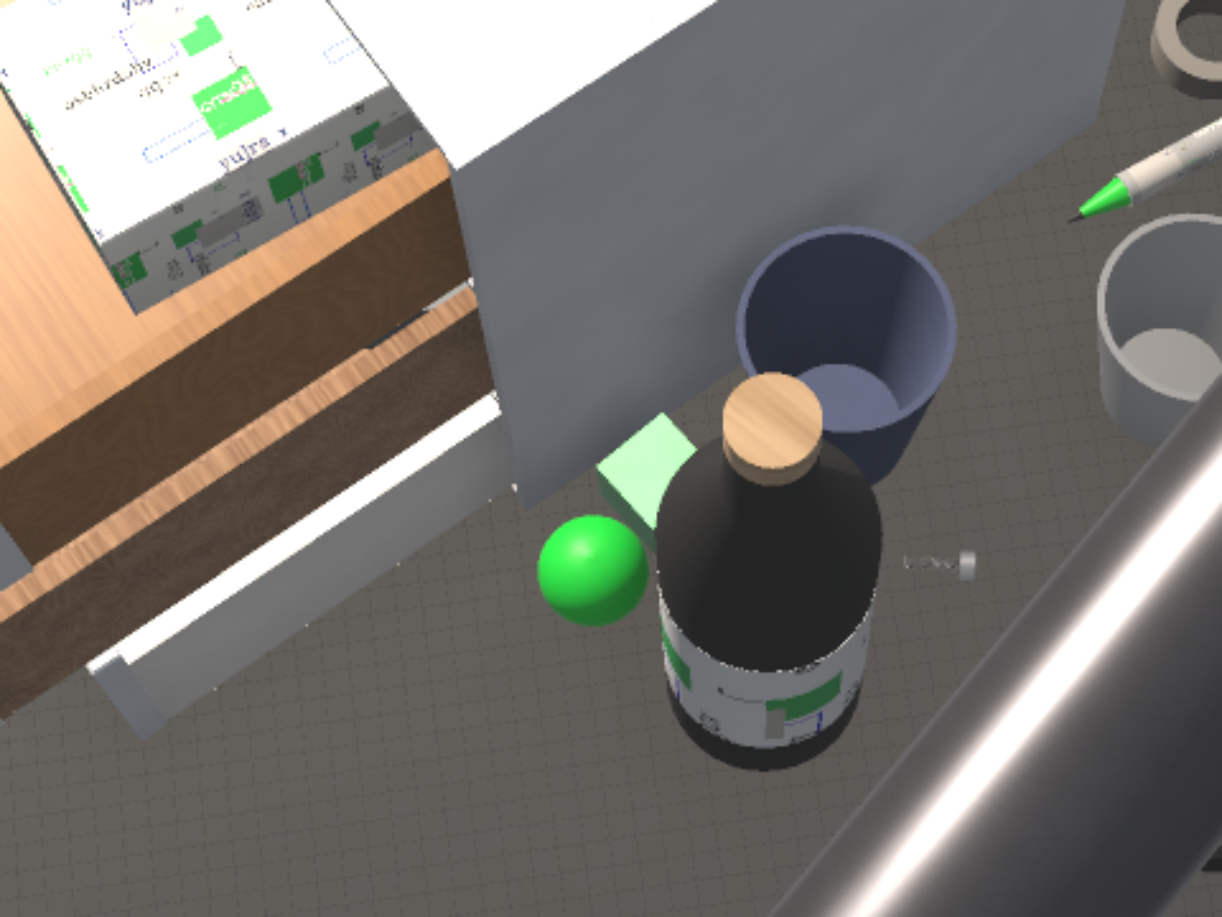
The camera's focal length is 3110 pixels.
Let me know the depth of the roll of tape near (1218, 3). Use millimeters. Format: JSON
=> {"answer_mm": 1309}
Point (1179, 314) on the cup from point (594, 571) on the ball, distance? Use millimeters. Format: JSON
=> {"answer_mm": 260}
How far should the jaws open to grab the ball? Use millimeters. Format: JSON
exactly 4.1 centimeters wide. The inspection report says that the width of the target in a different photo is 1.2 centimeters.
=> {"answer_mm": 41}
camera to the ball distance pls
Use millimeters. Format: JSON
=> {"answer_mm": 1186}
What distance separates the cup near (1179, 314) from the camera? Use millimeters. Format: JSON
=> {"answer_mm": 1258}
